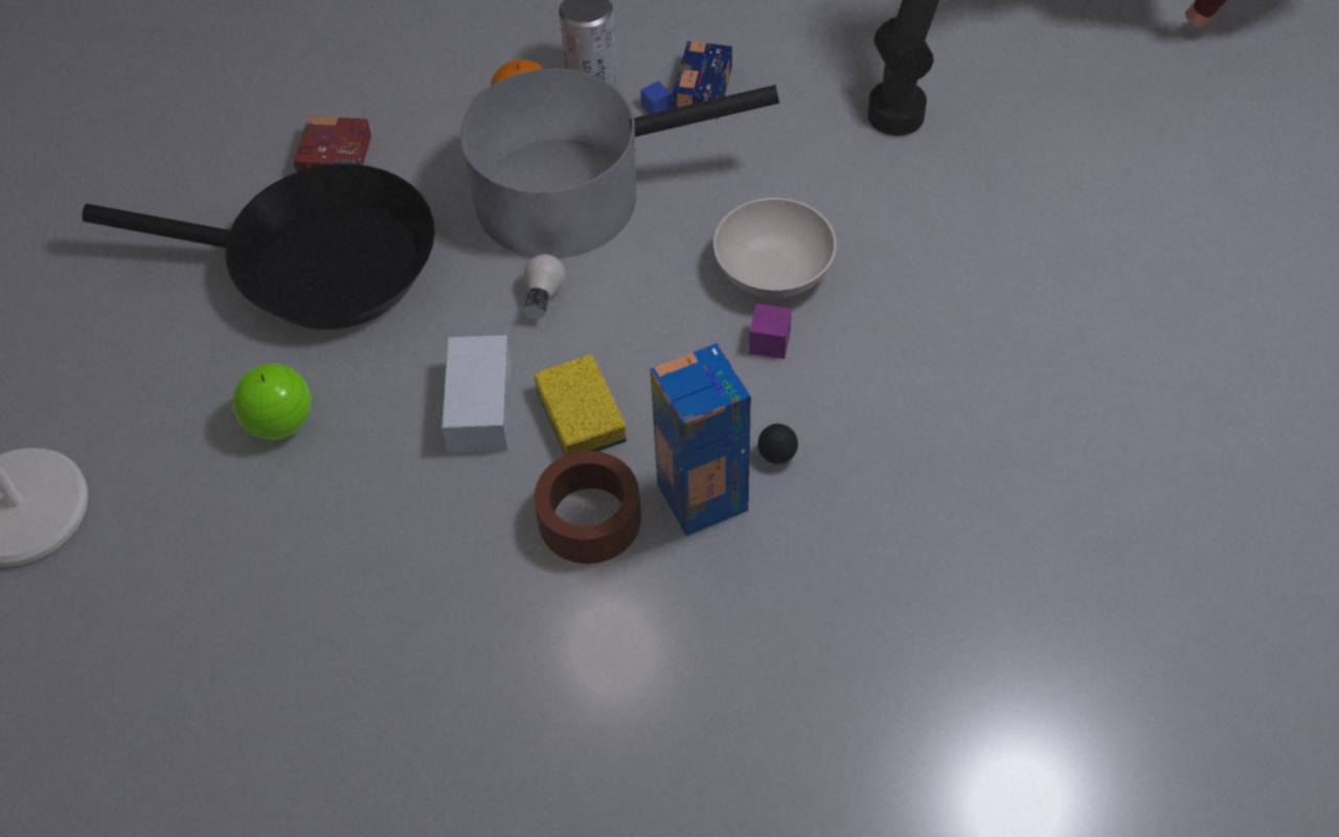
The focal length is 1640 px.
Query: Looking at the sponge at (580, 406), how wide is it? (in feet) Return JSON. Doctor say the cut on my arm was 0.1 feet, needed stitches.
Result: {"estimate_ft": 0.2}
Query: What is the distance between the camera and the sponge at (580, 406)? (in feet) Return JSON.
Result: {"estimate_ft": 5.7}
